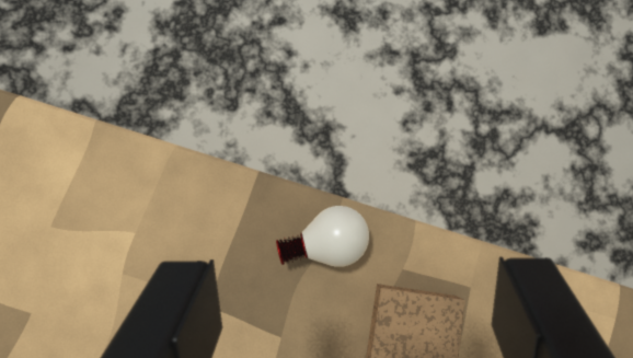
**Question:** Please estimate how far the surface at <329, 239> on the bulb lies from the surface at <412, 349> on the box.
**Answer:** Between the surface at <329, 239> on the bulb and the surface at <412, 349> on the box, the distance is 8.8 centimetres.

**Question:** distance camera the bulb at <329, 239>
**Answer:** The distance between the lens and the bulb at <329, 239> is 29.8 centimetres.

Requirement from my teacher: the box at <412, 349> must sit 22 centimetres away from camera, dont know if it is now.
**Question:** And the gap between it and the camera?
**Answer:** The distance from the camera to the box at <412, 349> is 30.9 centimetres.

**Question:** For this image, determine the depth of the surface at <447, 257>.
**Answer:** The distance between the lens and the surface at <447, 257> is 33.4 centimetres.

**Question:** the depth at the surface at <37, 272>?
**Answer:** The camera sees the surface at <37, 272> at a depth of 33.2 centimetres.

